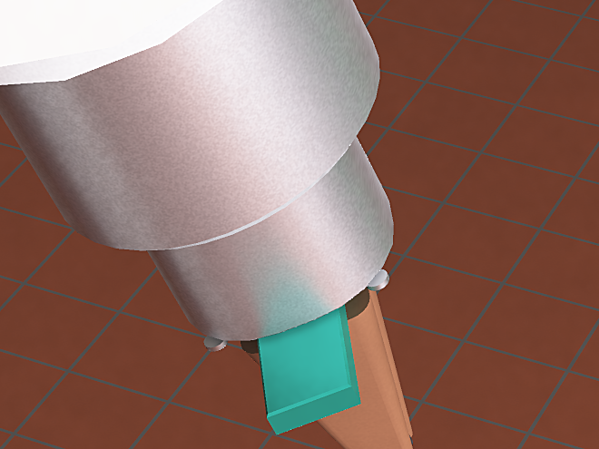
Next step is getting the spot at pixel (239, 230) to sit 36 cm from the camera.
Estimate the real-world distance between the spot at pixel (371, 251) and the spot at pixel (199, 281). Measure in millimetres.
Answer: A straight line from the spot at pixel (371, 251) to the spot at pixel (199, 281) would be 35 mm long.
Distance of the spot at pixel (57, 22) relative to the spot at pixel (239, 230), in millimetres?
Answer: The straight-line distance between the spot at pixel (239, 230) and the spot at pixel (57, 22) is 79 mm.
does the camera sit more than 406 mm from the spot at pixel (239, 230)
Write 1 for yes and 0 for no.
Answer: 1
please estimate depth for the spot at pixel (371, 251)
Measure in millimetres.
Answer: Measured from the camera, the spot at pixel (371, 251) is 565 mm away.
